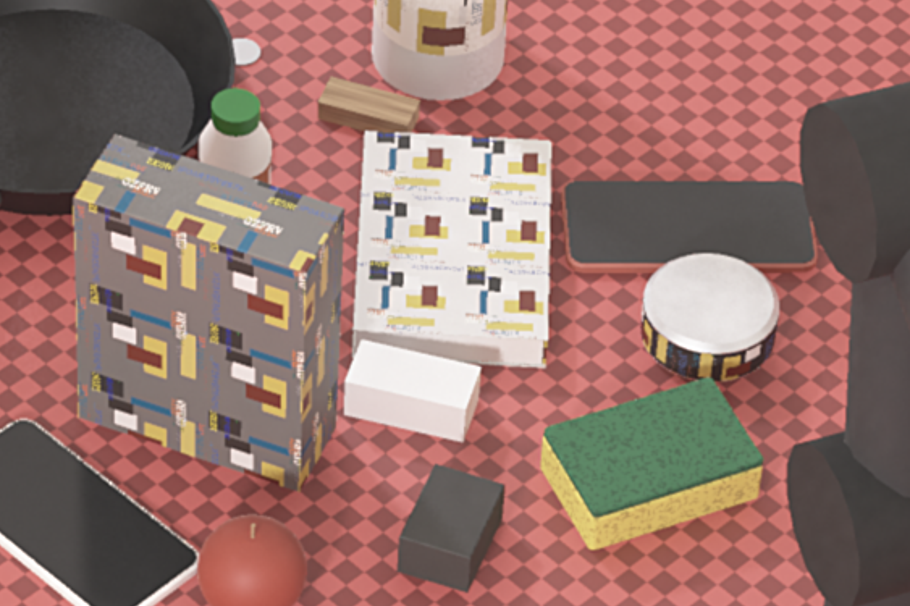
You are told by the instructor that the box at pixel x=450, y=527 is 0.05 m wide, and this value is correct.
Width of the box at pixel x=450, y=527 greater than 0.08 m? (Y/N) N
